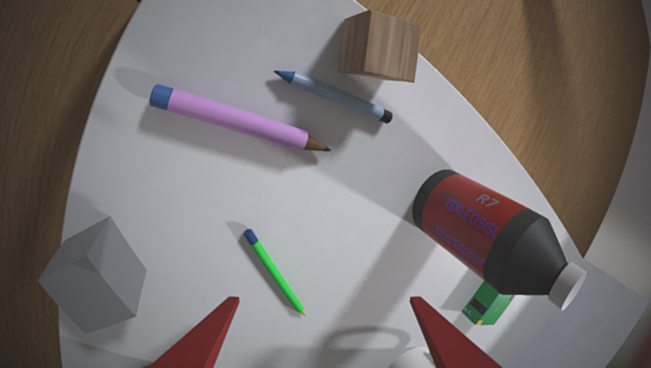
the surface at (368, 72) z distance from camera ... 15.7 cm.
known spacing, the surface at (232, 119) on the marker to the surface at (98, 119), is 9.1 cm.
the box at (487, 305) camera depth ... 33.7 cm.
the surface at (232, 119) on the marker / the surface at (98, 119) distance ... 9.1 cm.
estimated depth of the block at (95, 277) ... 12.5 cm.
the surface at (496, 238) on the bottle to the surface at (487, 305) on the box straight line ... 24 cm.
